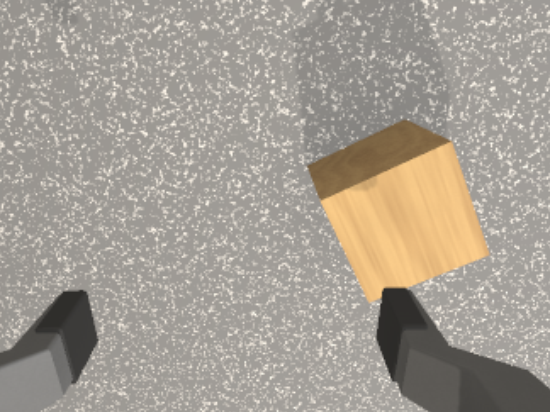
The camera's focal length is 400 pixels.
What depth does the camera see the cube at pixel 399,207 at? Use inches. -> 6.4
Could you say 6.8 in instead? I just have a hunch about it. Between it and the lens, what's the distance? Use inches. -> 6.4
